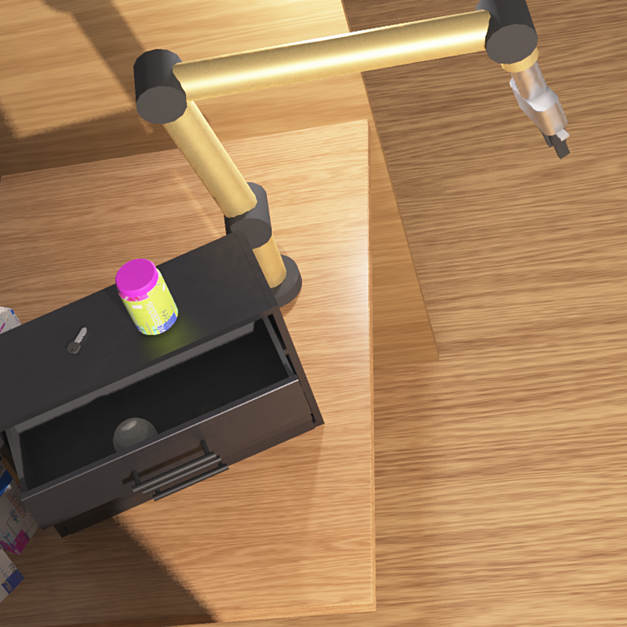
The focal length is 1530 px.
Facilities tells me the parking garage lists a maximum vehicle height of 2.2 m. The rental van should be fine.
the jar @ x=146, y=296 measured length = 0.12 m
